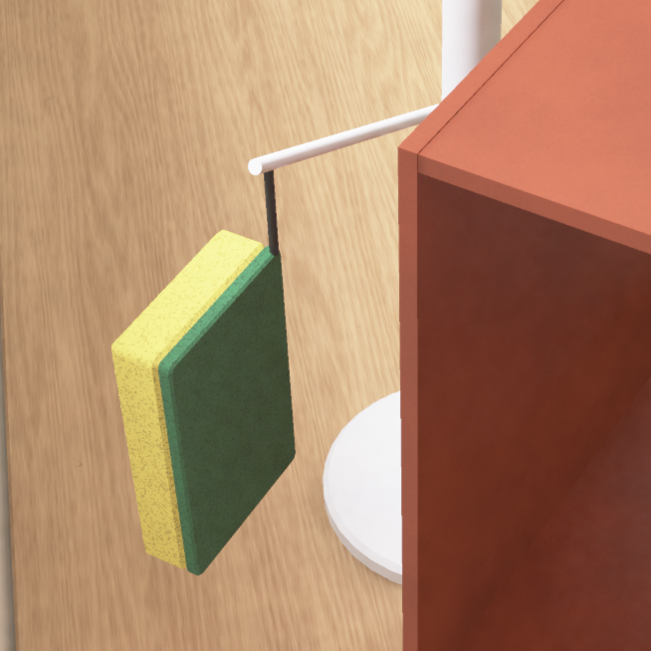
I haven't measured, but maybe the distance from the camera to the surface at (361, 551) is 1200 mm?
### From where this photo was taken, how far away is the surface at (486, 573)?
598 mm

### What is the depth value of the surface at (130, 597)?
912 mm

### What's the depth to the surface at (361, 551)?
914 mm

